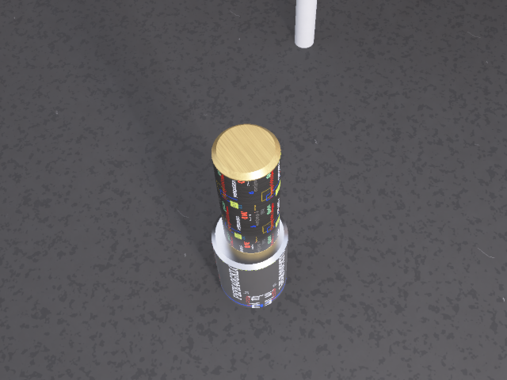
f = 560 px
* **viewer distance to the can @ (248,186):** 421 mm
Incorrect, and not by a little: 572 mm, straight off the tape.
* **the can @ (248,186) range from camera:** 572 mm
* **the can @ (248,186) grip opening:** 68 mm
